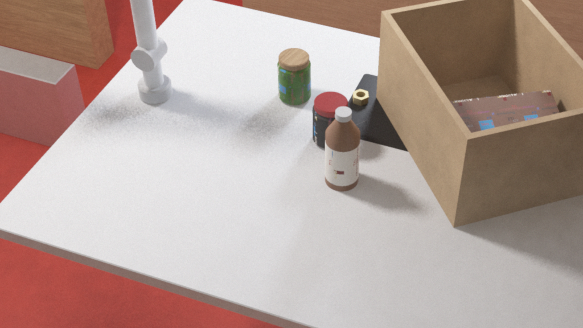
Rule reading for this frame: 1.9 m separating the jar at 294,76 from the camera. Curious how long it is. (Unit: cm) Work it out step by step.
Distance = 190.0 cm (from the question)
Edges: (294, 48), (294, 105)
Size in pixels = 105 − 48 = 57 px
Focal length ≈ 870 px
True size = distance × size in pixels ÷ focal length = 190.0 × 57 ÷ 870 = 12.4 cm
